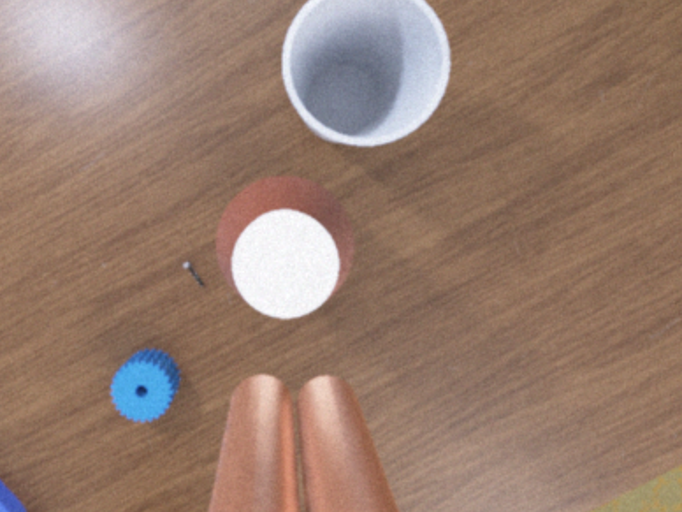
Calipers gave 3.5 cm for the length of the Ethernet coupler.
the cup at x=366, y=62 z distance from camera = 28.2 cm
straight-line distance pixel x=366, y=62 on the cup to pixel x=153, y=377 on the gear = 22.8 cm
